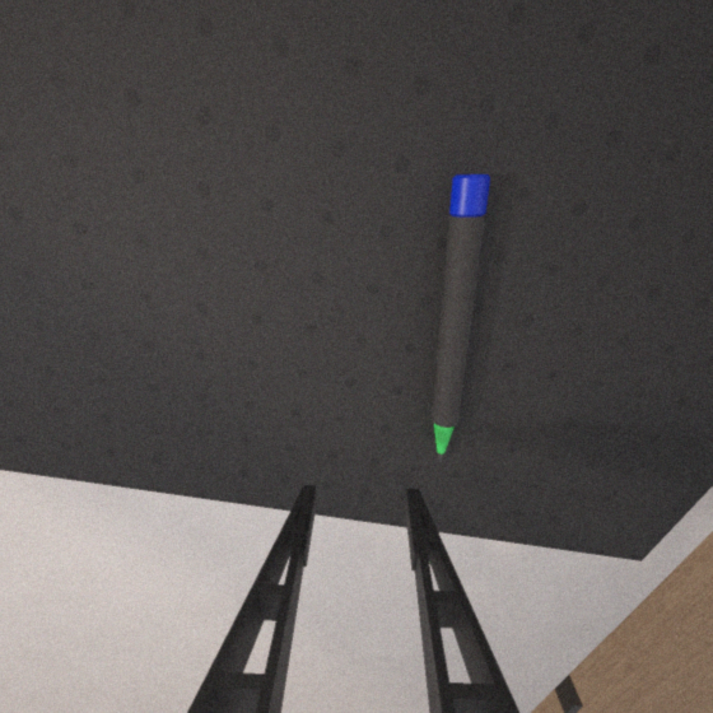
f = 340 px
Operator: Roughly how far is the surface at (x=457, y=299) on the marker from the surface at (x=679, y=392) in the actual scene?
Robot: 13.5 centimeters
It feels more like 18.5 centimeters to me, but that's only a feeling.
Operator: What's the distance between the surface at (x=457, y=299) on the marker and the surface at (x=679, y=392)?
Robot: 13.5 centimeters
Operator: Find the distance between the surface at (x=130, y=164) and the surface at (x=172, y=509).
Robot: 19 centimeters
